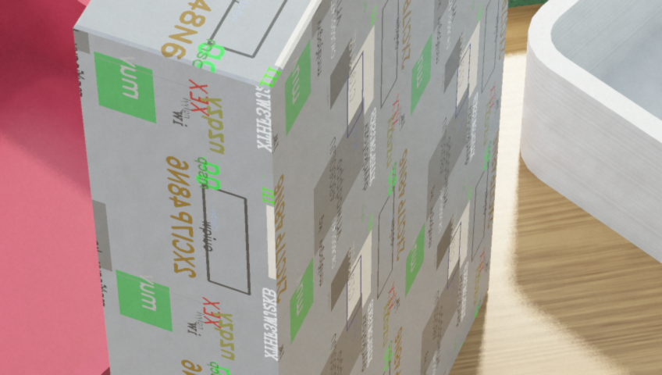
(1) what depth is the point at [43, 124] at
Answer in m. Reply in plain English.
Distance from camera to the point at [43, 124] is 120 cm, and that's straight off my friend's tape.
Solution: That's 1.2 m.
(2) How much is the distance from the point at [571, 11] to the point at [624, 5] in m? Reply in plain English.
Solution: 0.045 m
